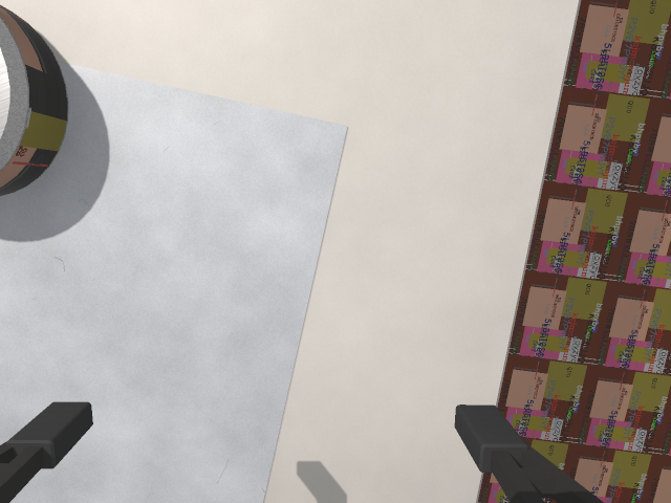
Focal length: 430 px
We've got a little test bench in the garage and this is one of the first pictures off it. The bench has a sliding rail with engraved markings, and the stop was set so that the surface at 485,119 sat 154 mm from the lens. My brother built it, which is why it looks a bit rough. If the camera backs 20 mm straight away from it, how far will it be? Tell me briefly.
That comes to 174 mm.

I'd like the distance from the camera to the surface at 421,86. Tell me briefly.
It's 151 mm away.

